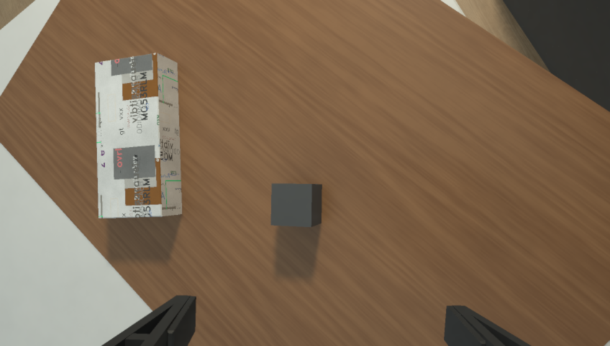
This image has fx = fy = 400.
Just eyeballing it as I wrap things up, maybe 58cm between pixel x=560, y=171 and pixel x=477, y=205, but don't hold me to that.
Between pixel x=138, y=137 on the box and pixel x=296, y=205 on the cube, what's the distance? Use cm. The straight-line distance between pixel x=138, y=137 on the box and pixel x=296, y=205 on the cube is 17cm.
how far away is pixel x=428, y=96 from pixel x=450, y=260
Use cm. Measured point to point, pixel x=450, y=260 and pixel x=428, y=96 are 13.9cm apart.
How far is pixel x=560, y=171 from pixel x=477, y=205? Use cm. The Euclidean distance from pixel x=560, y=171 to pixel x=477, y=205 measures 6.7cm.
